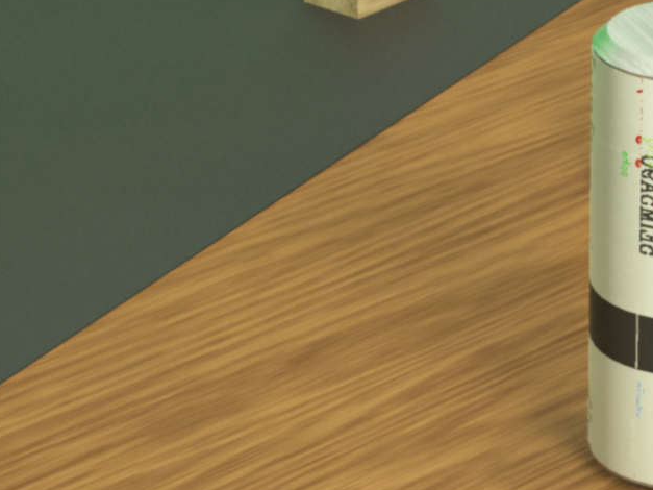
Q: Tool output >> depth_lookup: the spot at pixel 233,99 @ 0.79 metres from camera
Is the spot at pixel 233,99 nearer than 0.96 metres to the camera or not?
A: Yes
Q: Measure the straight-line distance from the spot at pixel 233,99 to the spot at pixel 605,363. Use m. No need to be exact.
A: 0.24 metres
